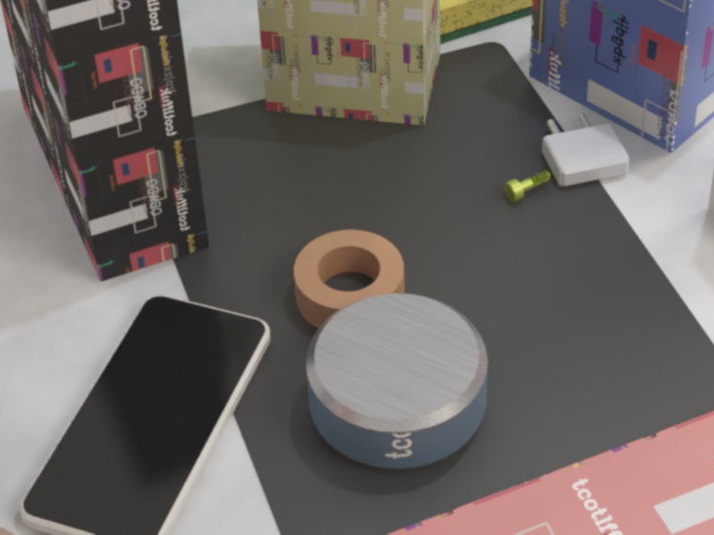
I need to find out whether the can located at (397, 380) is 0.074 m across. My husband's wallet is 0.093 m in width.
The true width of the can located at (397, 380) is 0.083 m.
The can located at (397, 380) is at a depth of 0.756 m.
